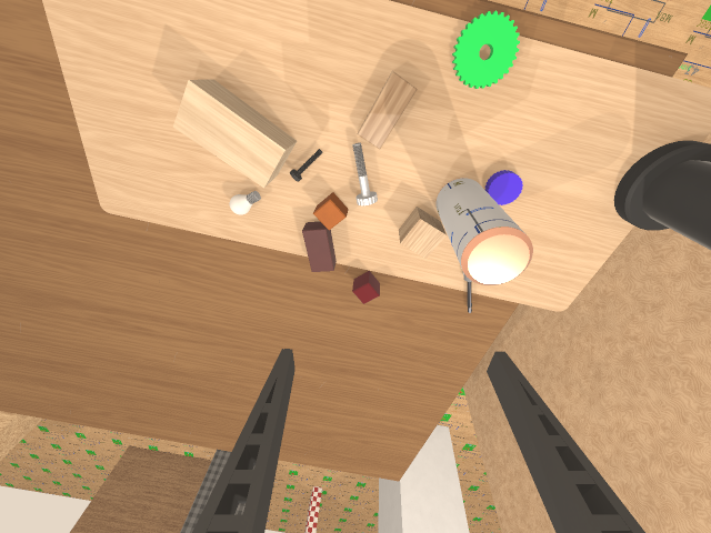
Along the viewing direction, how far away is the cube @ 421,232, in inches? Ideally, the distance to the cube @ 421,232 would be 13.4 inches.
About 12.7 inches.
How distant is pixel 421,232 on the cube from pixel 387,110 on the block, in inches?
~5 inches
